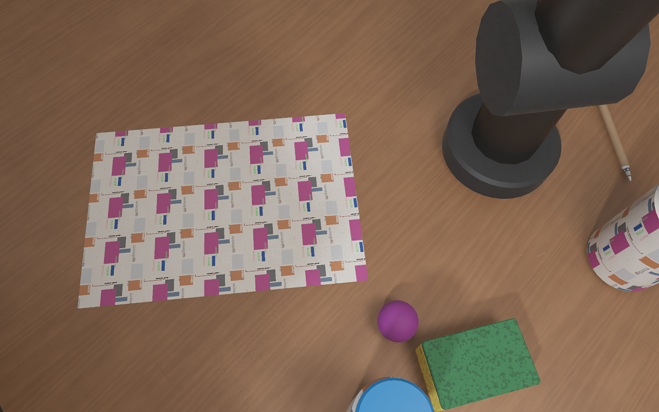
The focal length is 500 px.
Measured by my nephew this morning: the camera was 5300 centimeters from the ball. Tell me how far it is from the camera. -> Roughly 46.4 centimeters. The 5300 centimeters figure must have the wrong number or unit.
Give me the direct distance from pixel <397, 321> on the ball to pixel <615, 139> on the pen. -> About 35 centimeters.
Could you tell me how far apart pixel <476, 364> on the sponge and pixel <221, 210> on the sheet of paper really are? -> About 30.5 centimeters.
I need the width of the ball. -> About 3.8 centimeters.
